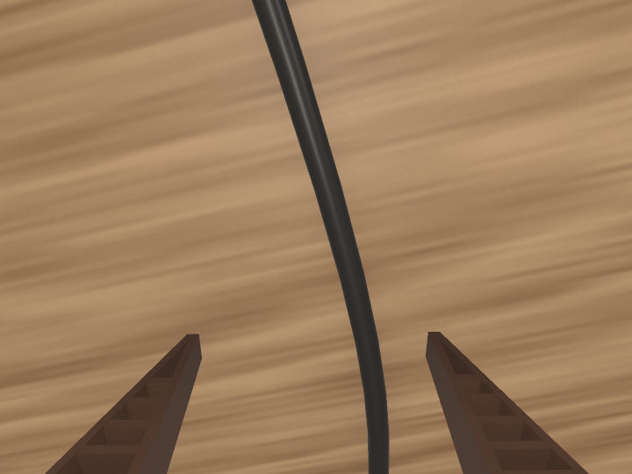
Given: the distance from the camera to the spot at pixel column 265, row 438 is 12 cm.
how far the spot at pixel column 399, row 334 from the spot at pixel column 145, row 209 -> 6.2 cm
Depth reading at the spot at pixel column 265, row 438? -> 12 cm
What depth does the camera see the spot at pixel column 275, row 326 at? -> 10.5 cm
